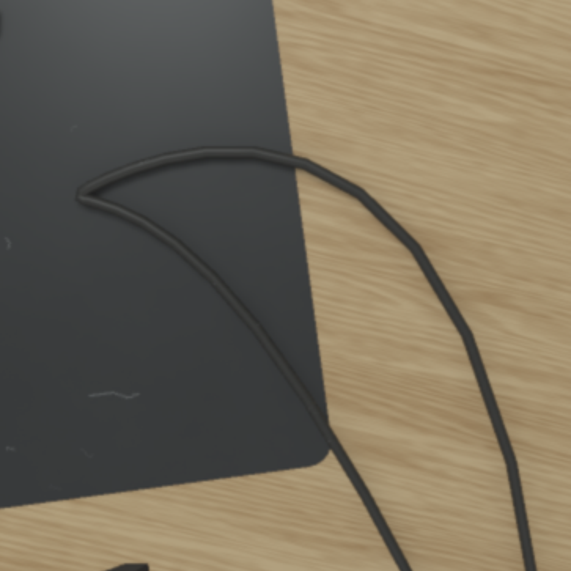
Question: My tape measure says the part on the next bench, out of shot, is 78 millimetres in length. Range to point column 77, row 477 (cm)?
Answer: ~36.9 centimeters

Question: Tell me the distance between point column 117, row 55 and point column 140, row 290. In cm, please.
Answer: ~10.2 centimeters

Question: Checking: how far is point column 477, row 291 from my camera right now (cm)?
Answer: ~36 centimeters

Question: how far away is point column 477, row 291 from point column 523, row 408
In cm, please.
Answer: ~5.7 centimeters

